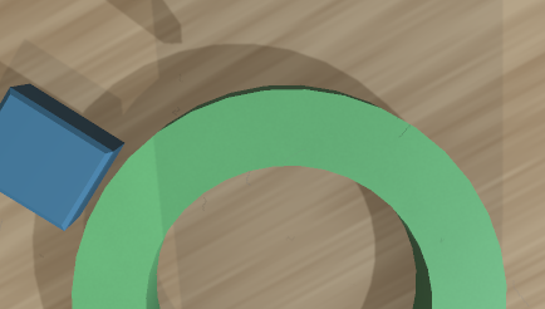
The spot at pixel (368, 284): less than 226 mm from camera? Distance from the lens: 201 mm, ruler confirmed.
Yep.
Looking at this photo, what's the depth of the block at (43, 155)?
178 mm.
